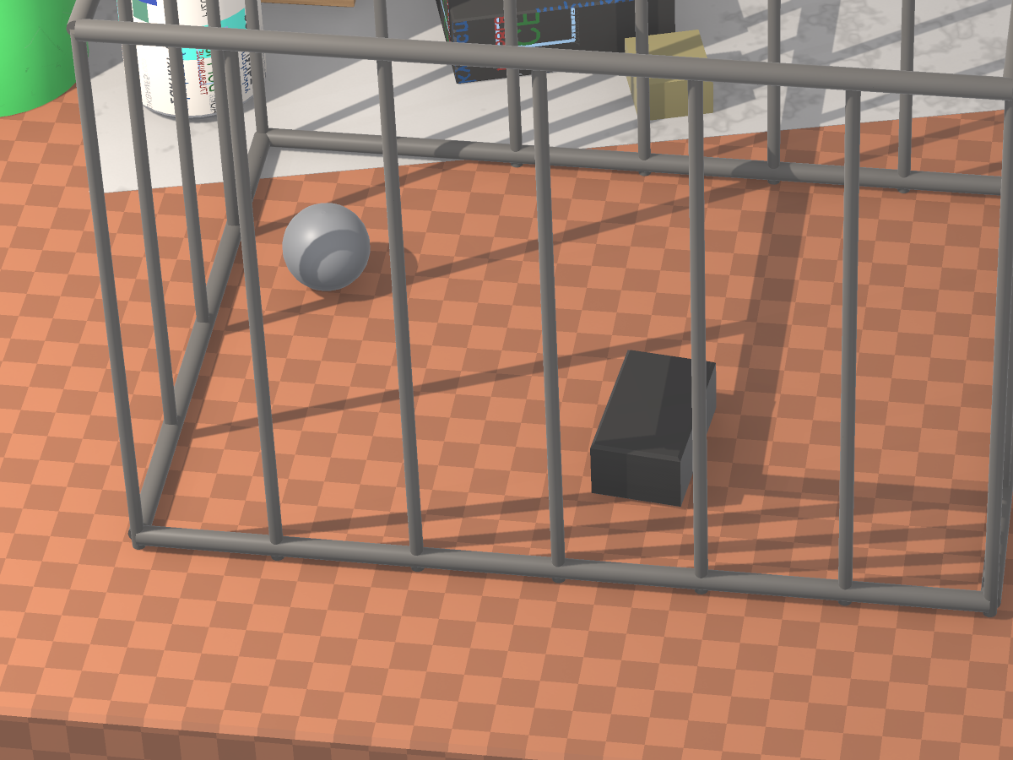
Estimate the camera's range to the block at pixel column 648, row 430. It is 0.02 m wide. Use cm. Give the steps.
Real span: about 2.0 cm (from the question)
Opposite edges: (601, 420), (691, 433)
Apparent span = sqrt((691 - 601)^2 + (433 - 420)^2) = 91 px
Focal length: about 4610 px
Distance from the camera = focal length * real span / apparent span = 4610 * 2.0 / 91 = 101.3 cm
